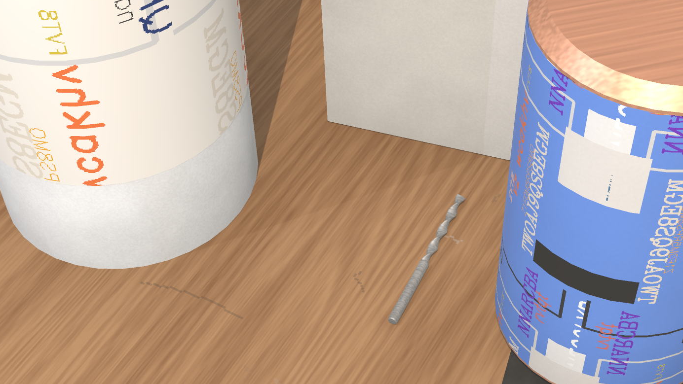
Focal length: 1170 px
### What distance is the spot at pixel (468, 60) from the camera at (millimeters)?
378

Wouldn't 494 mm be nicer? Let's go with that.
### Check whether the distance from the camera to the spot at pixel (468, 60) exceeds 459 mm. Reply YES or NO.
NO.

